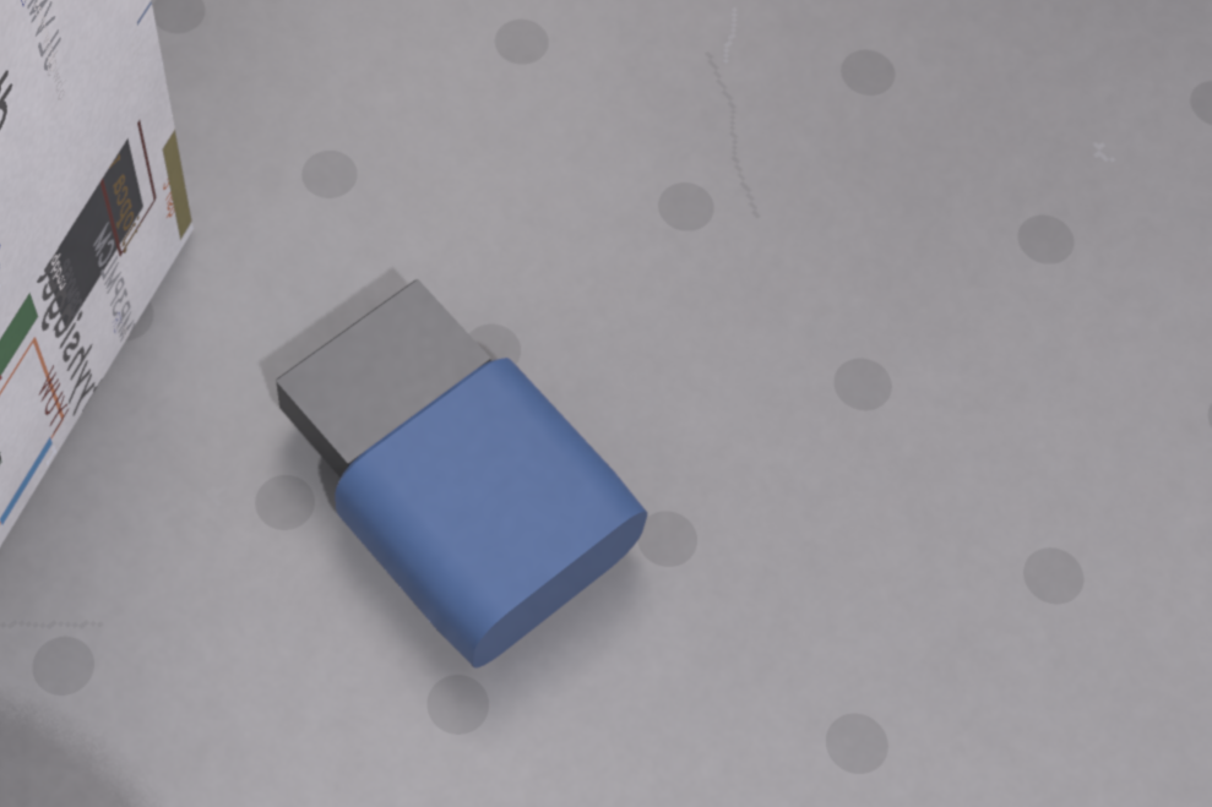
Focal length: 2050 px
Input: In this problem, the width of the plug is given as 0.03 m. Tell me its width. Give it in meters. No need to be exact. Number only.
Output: 0.03
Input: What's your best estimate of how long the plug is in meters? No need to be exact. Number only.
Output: 0.05
